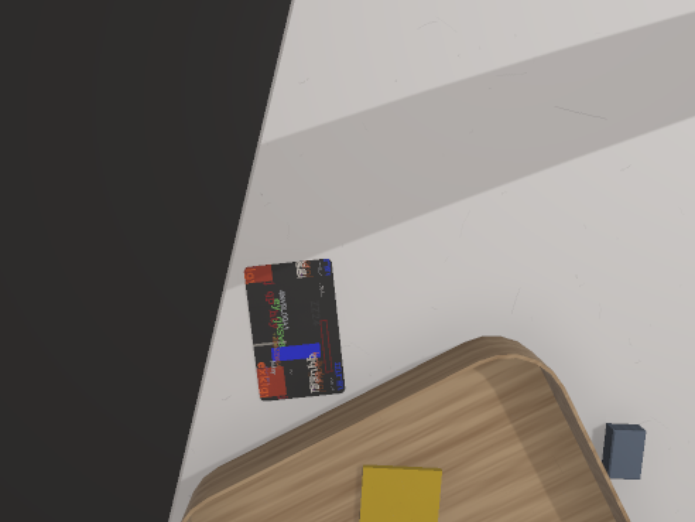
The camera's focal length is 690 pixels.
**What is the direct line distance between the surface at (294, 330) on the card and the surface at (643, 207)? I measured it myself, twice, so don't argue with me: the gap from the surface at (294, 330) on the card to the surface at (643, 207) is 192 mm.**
192 mm

